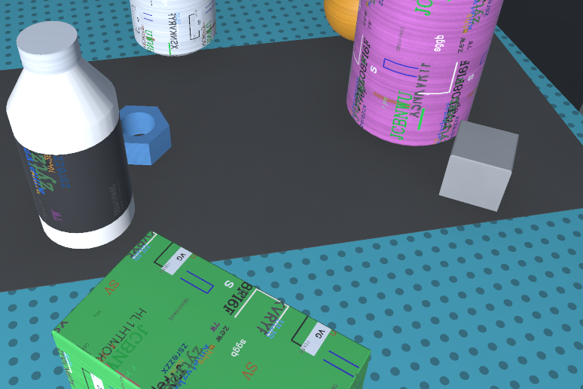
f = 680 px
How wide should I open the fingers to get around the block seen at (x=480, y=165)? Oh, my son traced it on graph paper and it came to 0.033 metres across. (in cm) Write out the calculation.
Physical size: about 3.3 cm (given)
So the width is 3.3 cm.
